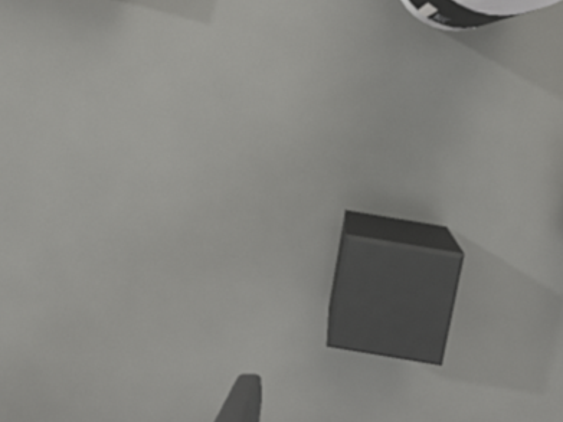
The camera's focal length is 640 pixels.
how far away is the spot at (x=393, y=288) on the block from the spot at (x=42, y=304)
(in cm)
13.9 cm.
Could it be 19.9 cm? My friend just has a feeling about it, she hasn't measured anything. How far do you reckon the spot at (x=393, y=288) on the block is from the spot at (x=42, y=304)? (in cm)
13.9 cm.
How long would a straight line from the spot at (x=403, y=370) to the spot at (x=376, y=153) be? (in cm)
8.5 cm.
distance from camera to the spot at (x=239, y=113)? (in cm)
23.4 cm.
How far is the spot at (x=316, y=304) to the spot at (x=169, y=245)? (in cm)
6 cm.
